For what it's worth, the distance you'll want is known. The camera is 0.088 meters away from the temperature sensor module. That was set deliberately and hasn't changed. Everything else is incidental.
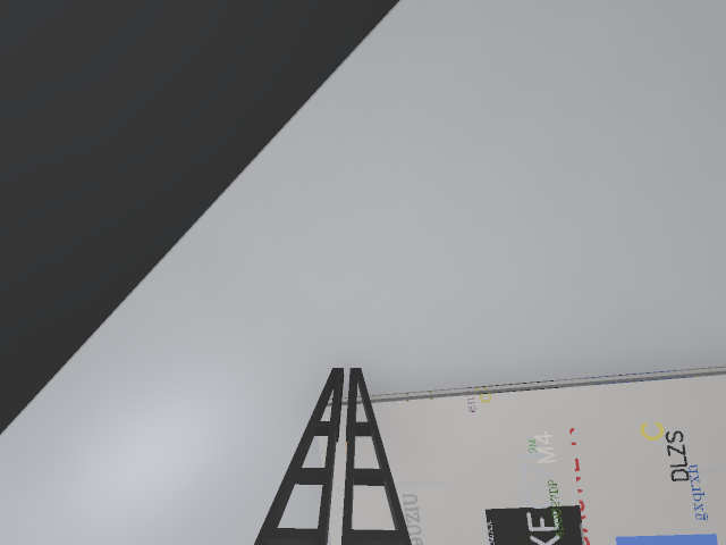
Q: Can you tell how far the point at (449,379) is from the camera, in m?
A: Approximately 0.146 meters.
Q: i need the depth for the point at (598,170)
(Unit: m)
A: 0.14 meters from the camera.
